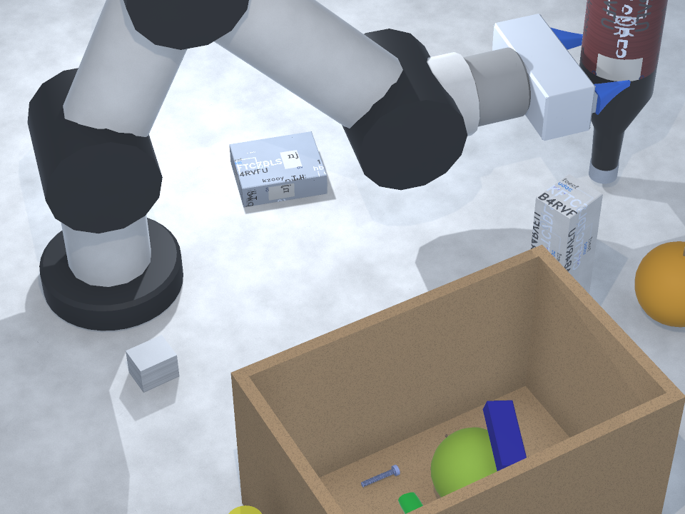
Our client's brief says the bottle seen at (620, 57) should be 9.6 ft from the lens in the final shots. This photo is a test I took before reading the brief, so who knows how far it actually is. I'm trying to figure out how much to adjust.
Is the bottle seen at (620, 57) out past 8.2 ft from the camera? nope
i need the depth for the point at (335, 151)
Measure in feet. 5.7 ft
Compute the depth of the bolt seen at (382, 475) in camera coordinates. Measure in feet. 4.6 ft
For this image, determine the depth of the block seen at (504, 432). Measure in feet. 4.4 ft
